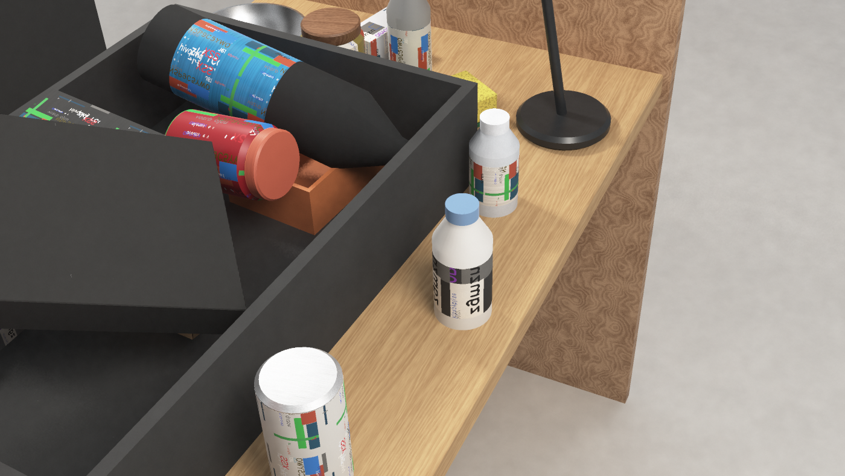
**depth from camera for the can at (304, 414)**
around 75.7 cm

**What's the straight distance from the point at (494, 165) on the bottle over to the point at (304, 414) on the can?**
around 39.9 cm

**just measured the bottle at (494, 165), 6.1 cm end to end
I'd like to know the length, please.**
6.1 cm

